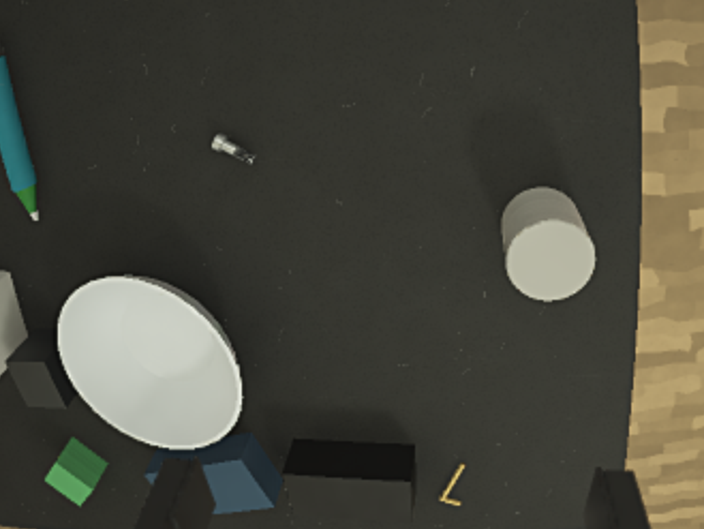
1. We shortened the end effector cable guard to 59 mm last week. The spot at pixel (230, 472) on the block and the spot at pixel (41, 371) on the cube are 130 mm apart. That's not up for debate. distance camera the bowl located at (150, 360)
about 329 mm
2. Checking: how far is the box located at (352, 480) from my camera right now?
about 308 mm
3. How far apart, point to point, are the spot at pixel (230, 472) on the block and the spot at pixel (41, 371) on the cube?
130 mm
